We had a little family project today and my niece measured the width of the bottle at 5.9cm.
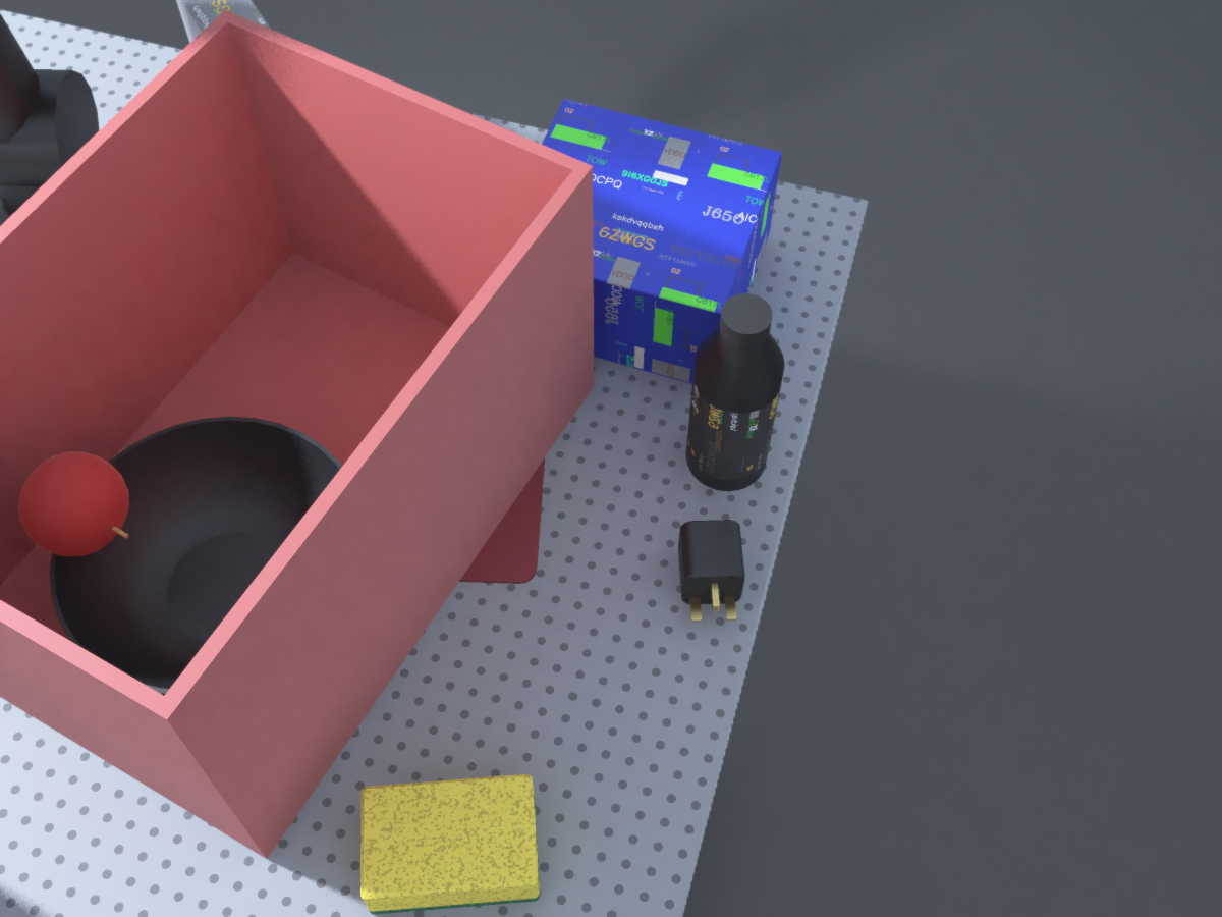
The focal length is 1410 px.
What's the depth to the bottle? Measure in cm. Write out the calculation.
Real span ~ 5.9 cm (your figure)
Edges: (693, 387), (778, 396)
Span in pixels = sqrt((778 - 693)**2 + (396 - 387)**2) = 85 px
Depth = focal length * real span / span in pixels = 1410 * 5.9 / 85 = 97.9 cm
